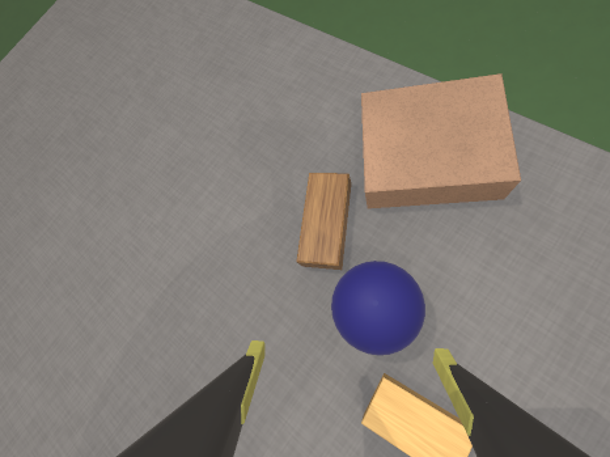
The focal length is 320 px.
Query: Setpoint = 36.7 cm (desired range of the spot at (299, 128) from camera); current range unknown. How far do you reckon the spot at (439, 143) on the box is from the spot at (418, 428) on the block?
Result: 17.6 cm
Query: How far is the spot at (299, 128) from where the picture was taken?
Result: 28.4 cm
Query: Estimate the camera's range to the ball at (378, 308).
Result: 17 cm
